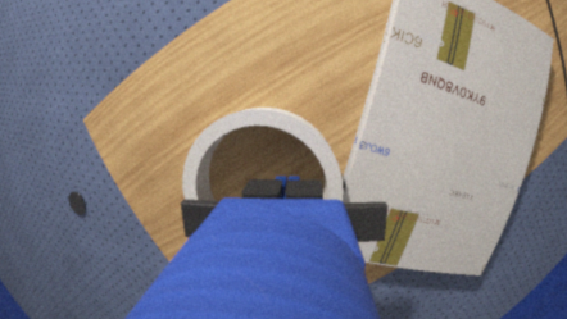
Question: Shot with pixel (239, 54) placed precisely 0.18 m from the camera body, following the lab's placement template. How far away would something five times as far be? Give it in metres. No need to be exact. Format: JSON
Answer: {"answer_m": 0.9}

